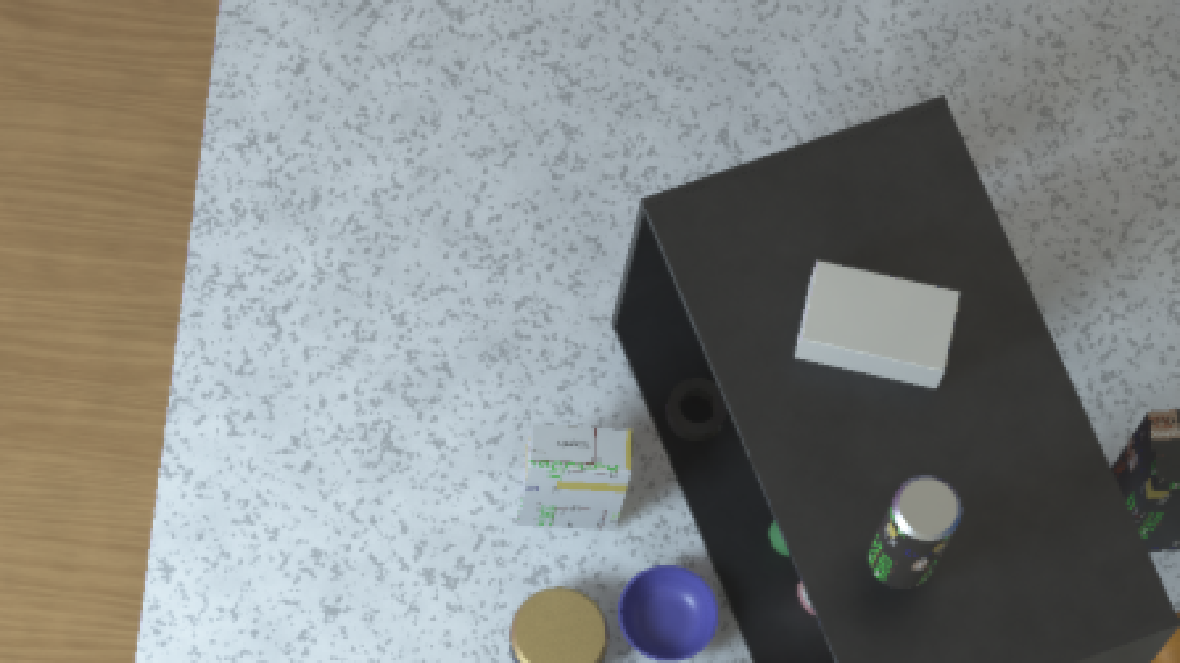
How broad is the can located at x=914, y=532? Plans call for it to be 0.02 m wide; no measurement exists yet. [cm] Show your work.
Distance: about 305.4 cm
Edge pixels: (885, 517), (944, 546)
Size in pixels = sqrt((944 - 885)^2 + (546 - 517)^2) = 66 px
Focal length: about 3980 px
Physical size = distance * size in pixels / focal length = 305.4 * 66 / 3980 = 5.1 cm
